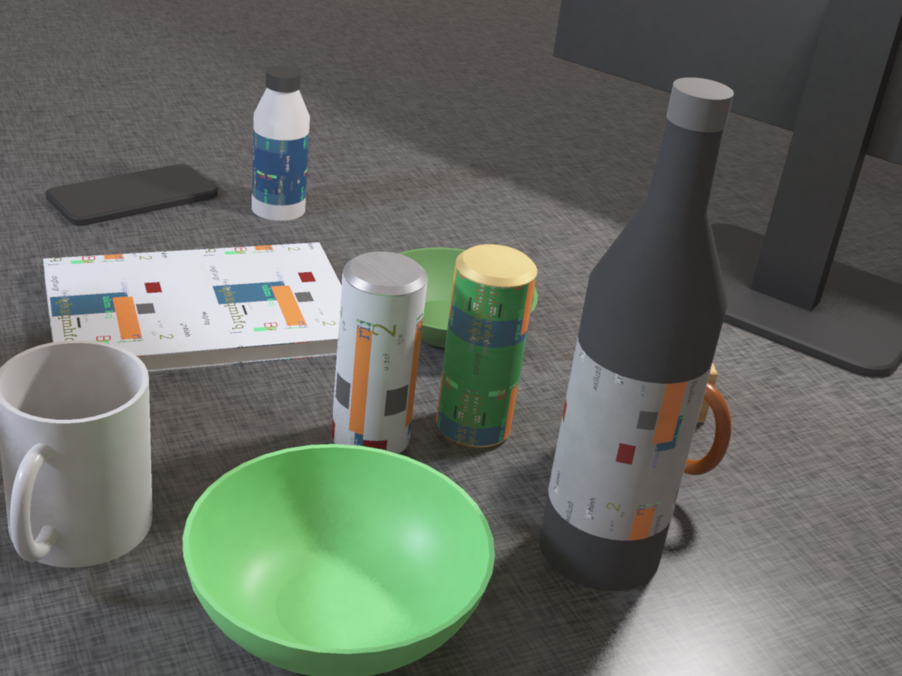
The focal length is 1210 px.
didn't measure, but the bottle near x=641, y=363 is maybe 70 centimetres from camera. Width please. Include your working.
Depth ≈ 65.7 cm
Endpoints: (581, 320), (716, 347)
Span in the image = sqrt((716 - 581)^2 + (347 - 320)^2) = 138 px
True span = depth * span in the image / focal length = 65.7 * 138 / 1210 = 7.5 cm
